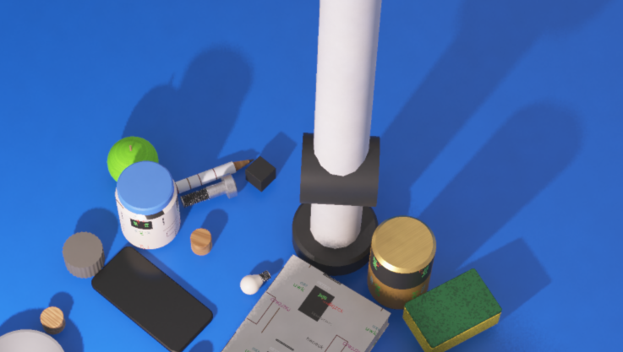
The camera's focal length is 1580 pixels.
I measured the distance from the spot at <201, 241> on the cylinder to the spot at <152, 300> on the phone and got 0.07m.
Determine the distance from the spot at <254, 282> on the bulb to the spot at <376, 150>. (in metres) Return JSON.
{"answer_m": 0.19}
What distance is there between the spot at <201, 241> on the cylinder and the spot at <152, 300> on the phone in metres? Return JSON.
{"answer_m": 0.07}
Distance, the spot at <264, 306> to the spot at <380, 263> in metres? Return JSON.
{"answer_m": 0.12}
